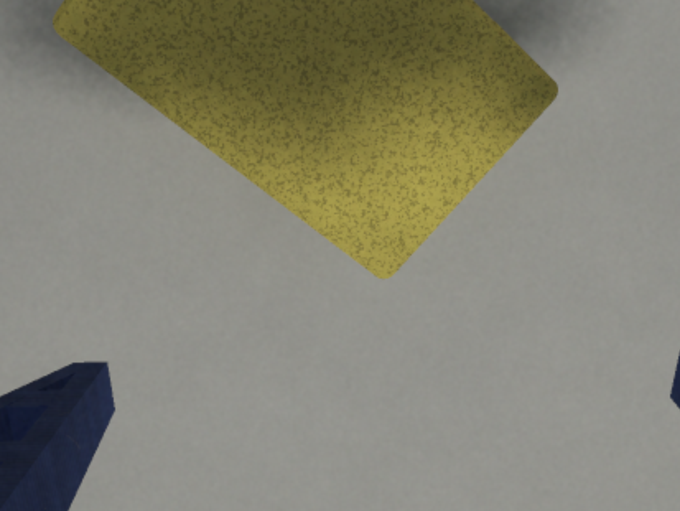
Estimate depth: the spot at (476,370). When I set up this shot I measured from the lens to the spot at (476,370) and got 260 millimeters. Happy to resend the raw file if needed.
260 millimeters
